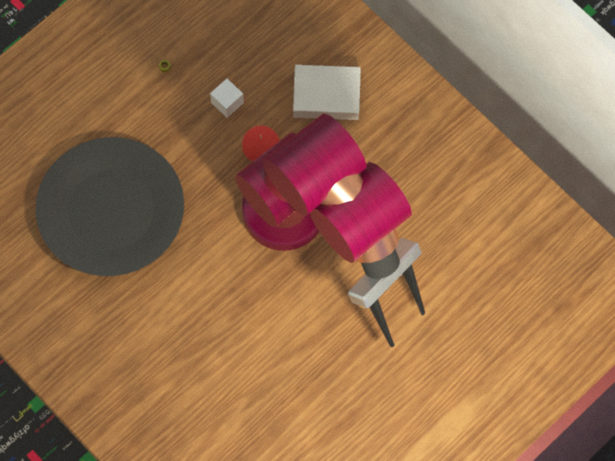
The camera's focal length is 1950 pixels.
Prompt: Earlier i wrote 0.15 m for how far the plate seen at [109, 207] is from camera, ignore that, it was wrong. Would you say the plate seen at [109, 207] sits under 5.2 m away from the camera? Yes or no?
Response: Yes.

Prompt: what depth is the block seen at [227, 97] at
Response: 3.43 m.

